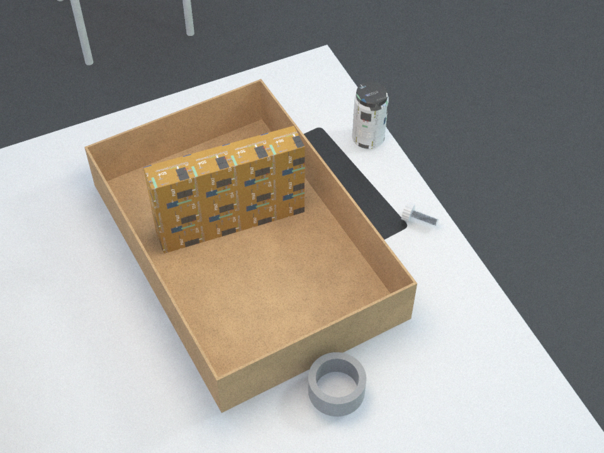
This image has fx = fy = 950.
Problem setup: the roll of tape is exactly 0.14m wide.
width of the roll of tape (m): 0.14
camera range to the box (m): 2.52
